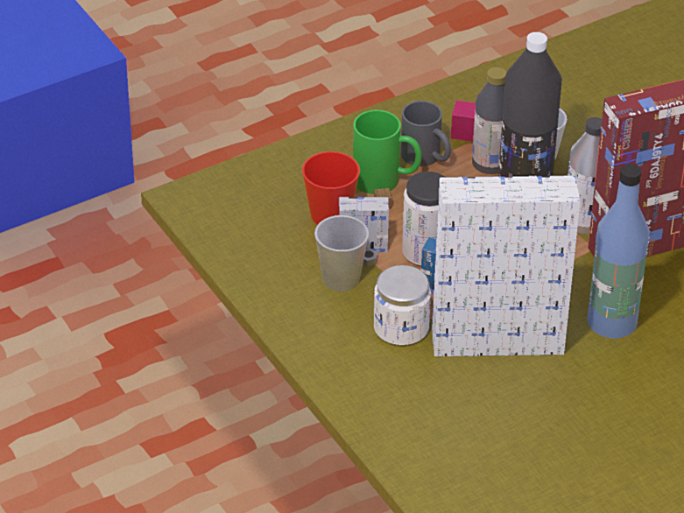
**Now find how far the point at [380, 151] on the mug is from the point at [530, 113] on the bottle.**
About 0.25 m.

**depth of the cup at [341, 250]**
About 3.5 m.

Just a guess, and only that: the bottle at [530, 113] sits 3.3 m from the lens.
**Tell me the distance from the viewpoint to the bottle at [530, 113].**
The camera is 3.58 m from the bottle at [530, 113].

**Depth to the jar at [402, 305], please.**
3.43 m.

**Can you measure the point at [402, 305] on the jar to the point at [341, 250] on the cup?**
0.14 m

